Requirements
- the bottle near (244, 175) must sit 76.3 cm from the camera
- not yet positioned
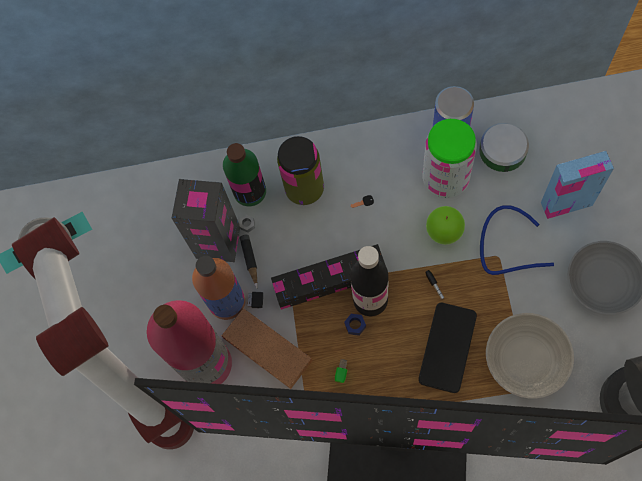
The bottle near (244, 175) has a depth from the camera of 150.3 cm.
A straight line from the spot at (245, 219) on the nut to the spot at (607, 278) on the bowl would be 63.7 cm long.
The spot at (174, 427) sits 142.6 cm from the camera.
